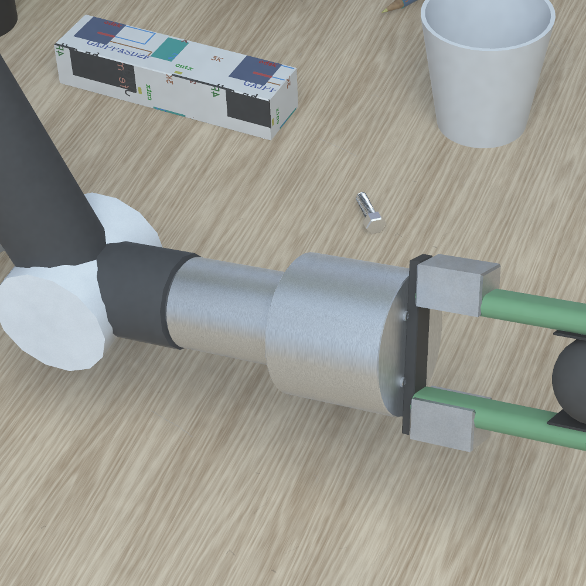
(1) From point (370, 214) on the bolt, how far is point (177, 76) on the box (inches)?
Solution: roughly 7.4 in
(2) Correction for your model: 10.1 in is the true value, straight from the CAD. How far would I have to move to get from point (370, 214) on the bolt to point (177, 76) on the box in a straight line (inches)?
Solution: 10.1 in
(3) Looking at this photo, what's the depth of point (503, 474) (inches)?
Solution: roughly 49.2 in
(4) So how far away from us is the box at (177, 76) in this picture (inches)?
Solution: roughly 62 in
